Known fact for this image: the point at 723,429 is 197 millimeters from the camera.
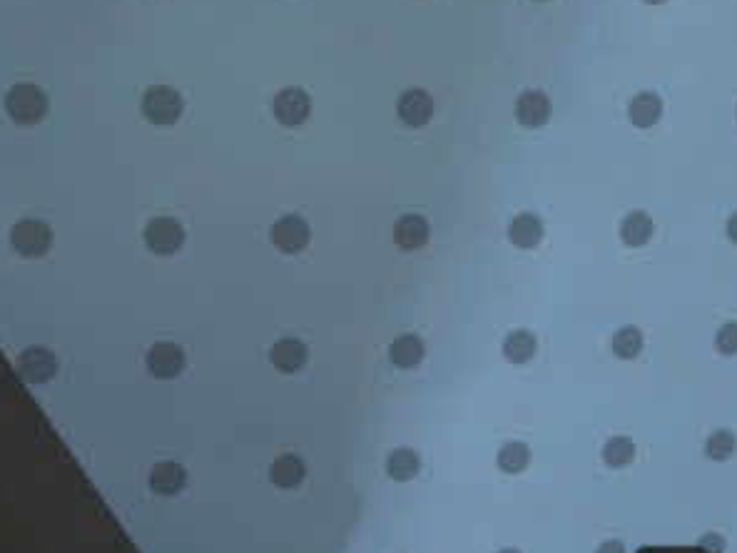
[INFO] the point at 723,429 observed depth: 197 millimeters
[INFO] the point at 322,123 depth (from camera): 168 millimeters
